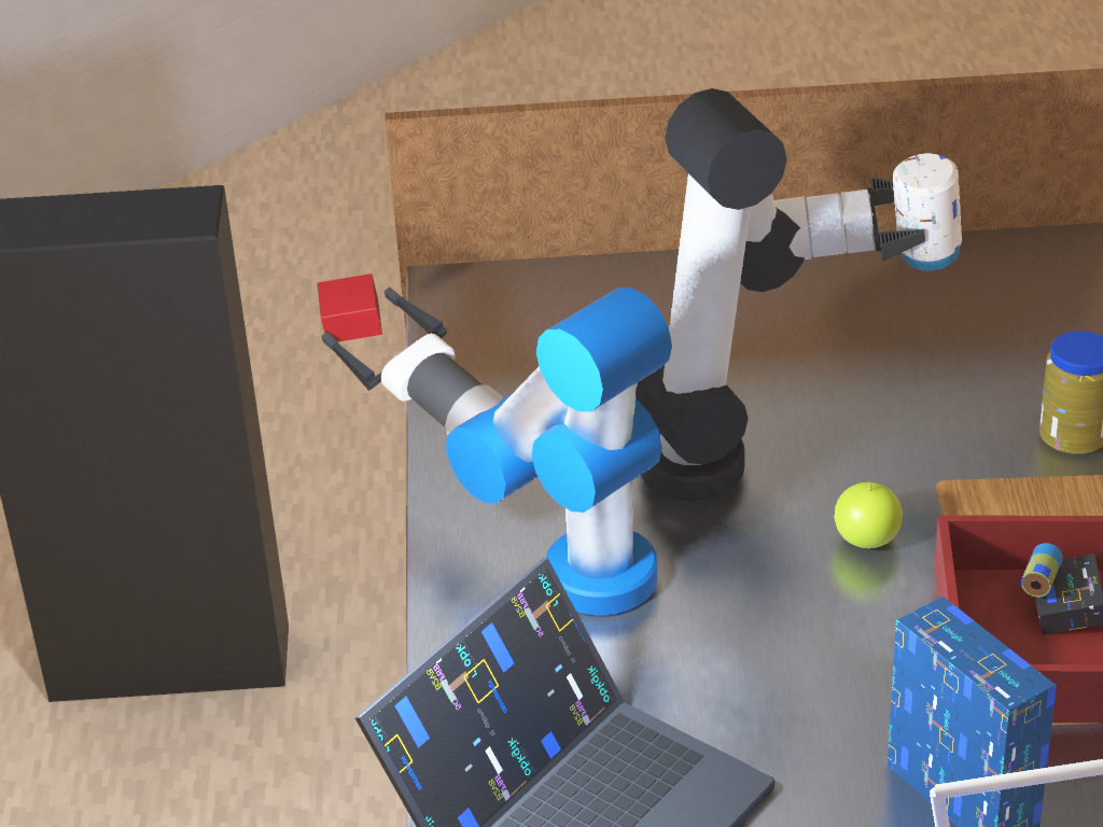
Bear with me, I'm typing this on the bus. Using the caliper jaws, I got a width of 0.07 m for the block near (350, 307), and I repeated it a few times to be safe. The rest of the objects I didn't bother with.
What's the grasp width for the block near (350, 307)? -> 0.07 m
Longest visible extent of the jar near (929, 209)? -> 0.14 m
